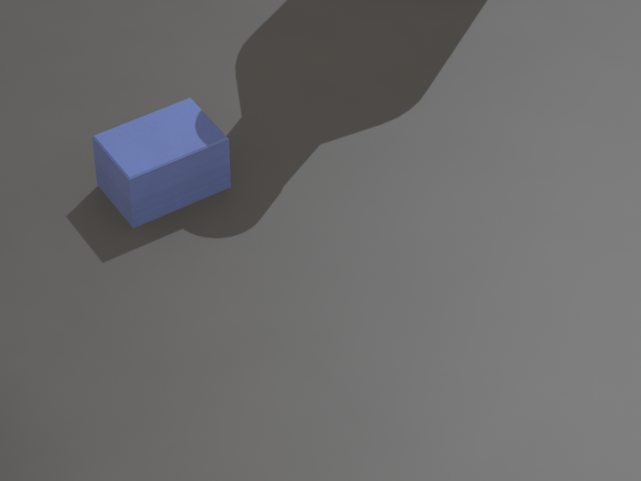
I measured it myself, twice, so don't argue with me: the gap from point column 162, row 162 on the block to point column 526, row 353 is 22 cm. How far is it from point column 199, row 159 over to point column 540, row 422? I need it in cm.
About 23.8 cm.

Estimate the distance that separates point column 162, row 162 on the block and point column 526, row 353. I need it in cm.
22 cm.

